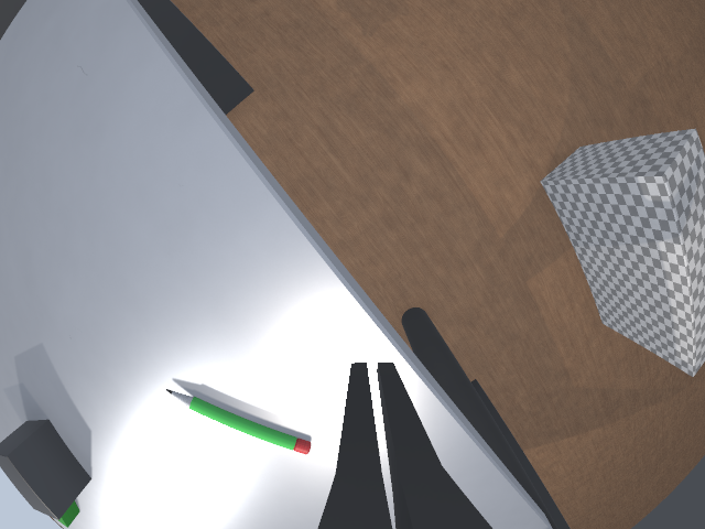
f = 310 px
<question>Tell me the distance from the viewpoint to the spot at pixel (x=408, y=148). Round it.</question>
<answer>It's 91cm away.</answer>
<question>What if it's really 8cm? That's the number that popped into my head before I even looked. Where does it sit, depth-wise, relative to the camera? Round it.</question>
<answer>Looks like 91cm.</answer>
